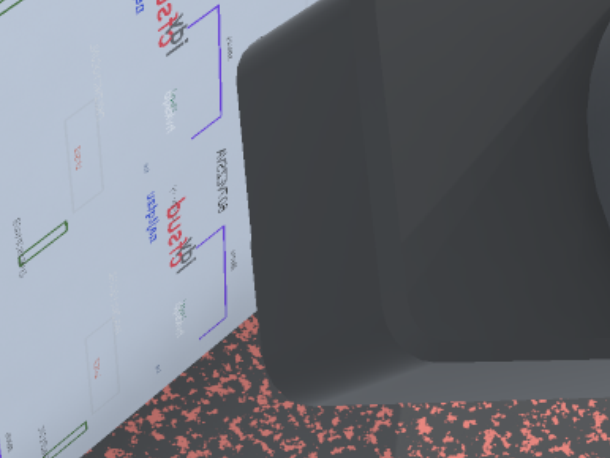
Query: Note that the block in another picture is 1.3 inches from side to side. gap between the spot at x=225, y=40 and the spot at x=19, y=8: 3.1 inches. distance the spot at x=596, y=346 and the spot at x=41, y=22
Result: About 8.6 inches.
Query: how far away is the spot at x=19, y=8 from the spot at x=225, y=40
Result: 3.1 inches.
